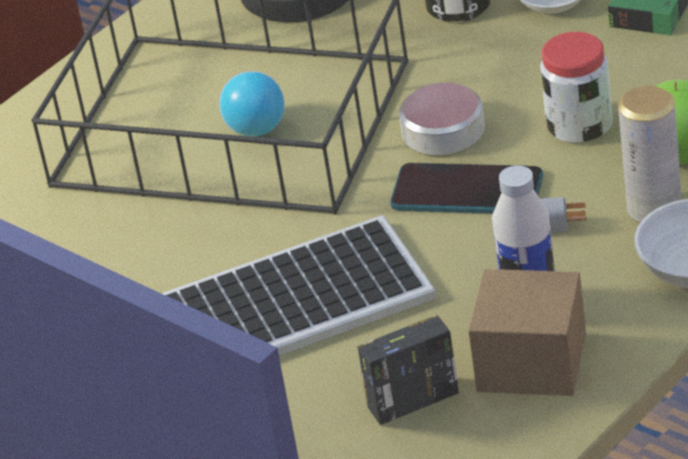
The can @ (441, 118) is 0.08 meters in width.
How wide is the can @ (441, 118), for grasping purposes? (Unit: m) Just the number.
0.08
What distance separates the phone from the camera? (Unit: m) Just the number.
2.62
